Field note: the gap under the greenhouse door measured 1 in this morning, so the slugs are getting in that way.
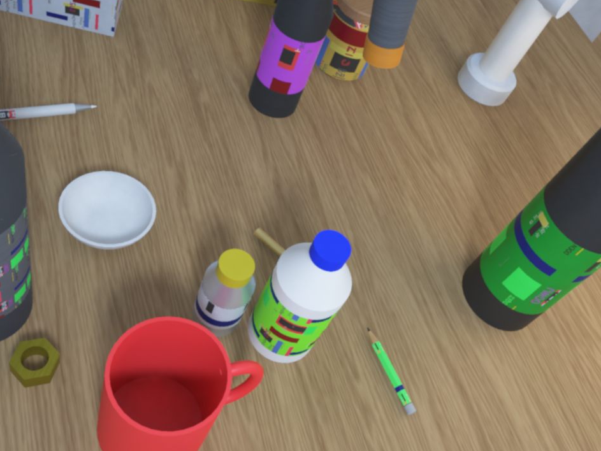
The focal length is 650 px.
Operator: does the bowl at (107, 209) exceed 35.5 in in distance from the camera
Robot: No
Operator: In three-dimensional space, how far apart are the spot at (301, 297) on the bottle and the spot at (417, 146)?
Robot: Roughly 14.7 in
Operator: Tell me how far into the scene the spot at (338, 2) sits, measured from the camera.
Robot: Roughly 30.4 in
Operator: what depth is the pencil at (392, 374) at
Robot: Roughly 23.9 in
